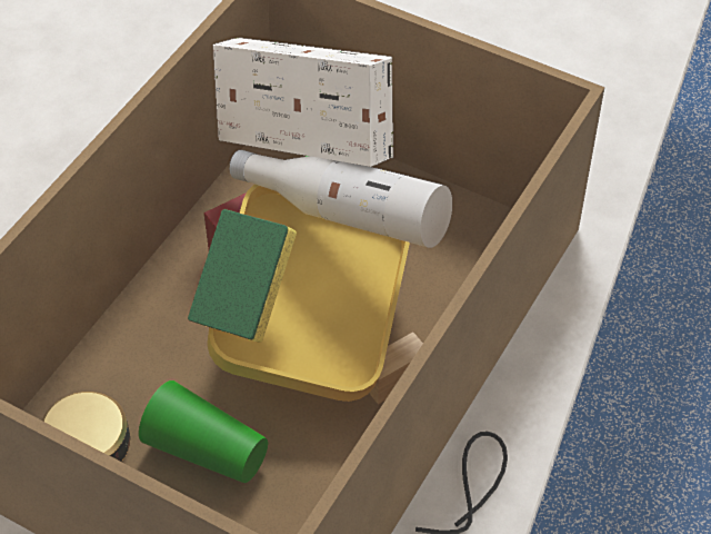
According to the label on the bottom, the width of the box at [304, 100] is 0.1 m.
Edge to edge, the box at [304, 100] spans 0.1 m.
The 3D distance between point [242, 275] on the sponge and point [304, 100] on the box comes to 0.17 m.
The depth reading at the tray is 1.42 m.
